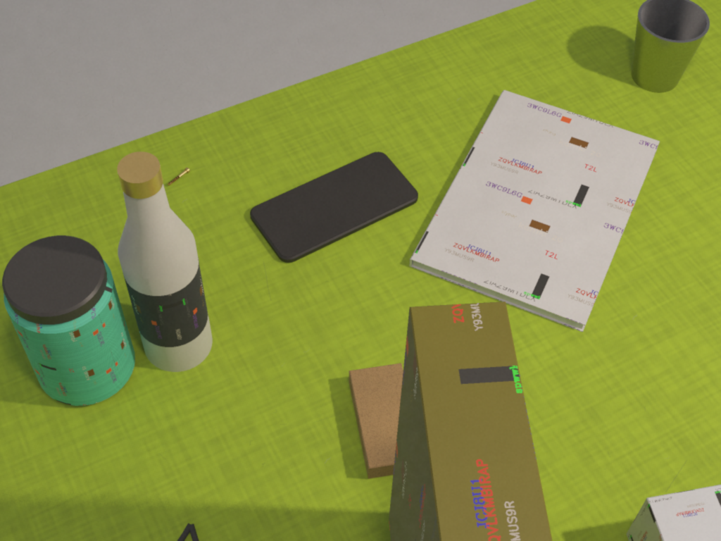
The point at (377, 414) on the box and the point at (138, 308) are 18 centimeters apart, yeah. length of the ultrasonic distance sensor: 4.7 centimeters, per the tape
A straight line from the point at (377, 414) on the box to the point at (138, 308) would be 18 centimeters long.
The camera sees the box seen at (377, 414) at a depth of 73.4 centimeters.
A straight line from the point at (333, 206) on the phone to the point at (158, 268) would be 21.9 centimeters long.
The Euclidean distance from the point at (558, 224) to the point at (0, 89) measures 140.2 centimeters.
